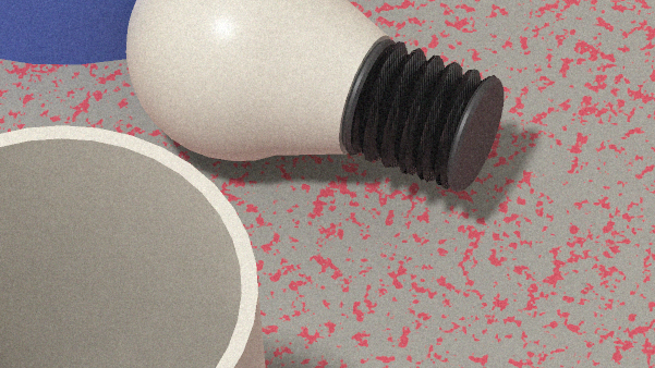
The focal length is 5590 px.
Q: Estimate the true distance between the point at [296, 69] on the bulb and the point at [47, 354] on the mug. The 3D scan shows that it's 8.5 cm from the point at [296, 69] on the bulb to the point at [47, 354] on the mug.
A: No need to estimate: it's 8.5 cm.
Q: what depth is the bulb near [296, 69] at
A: Depth: 113.8 cm.
